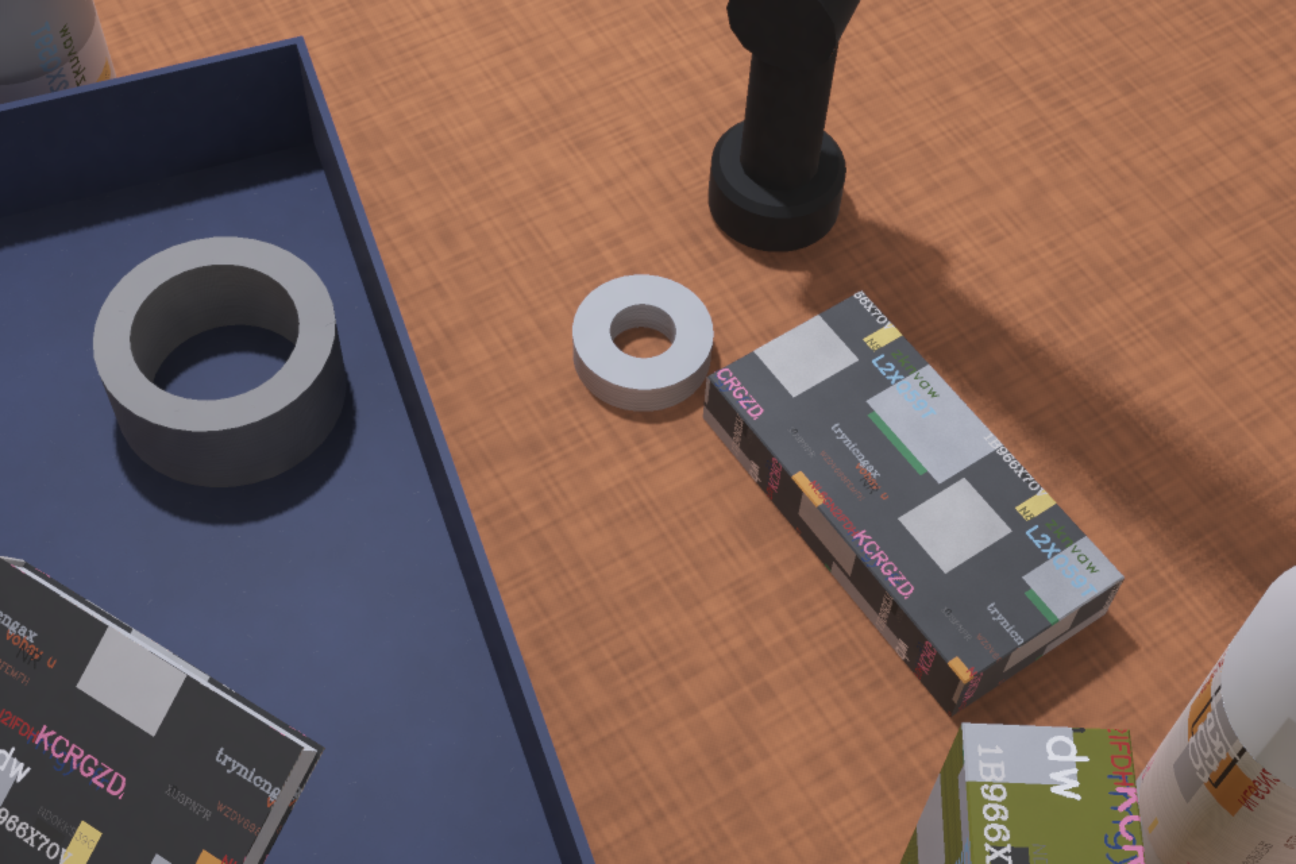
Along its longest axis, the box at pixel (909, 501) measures 18.9 cm.
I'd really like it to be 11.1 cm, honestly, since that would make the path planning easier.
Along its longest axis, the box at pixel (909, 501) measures 18.9 cm.
